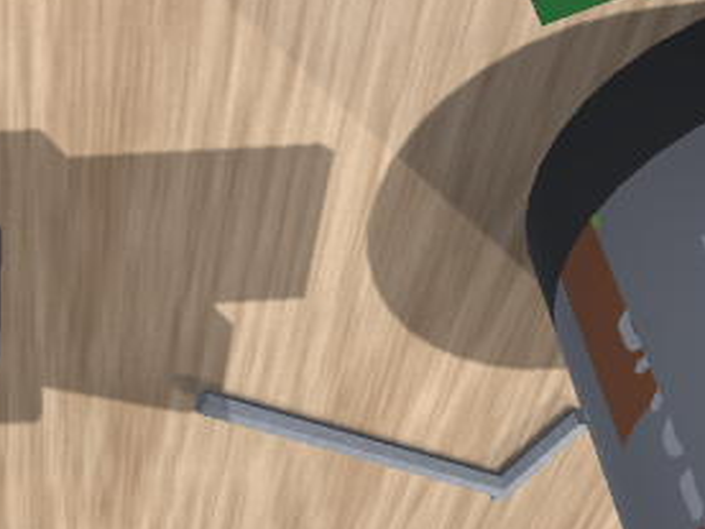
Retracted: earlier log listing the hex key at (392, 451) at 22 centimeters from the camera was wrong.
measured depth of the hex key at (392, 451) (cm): 20.6
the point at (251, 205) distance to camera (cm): 16.8
